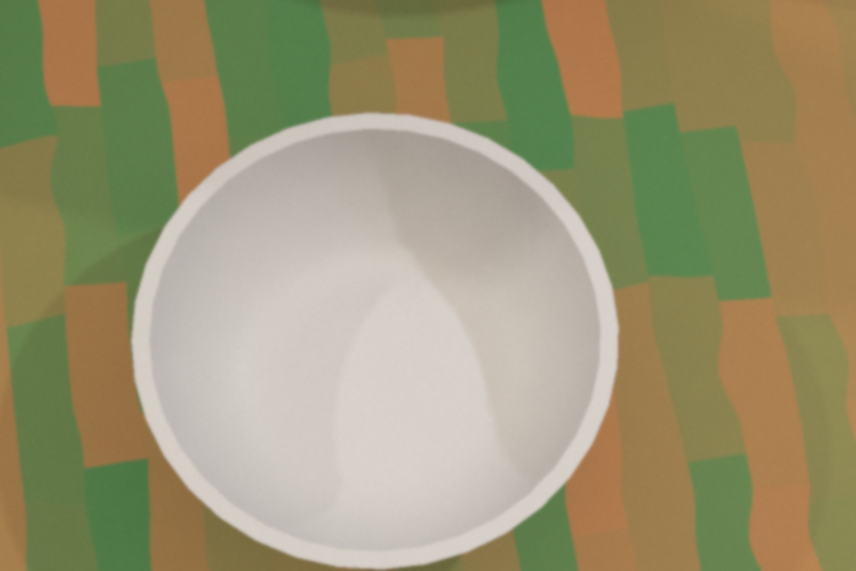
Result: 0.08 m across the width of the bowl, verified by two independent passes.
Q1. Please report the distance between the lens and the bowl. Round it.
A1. around 0.37 m

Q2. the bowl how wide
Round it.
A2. 0.08 m

